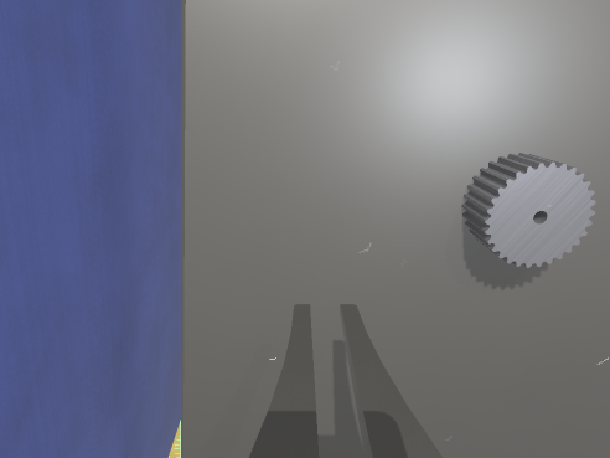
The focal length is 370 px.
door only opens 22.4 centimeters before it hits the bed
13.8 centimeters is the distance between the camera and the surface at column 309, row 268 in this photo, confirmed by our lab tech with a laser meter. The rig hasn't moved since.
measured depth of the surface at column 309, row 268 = 13.8 centimeters
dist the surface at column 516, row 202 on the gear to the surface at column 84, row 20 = 14.1 centimeters
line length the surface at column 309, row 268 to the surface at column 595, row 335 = 12.2 centimeters
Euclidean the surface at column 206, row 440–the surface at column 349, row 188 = 12.6 centimeters
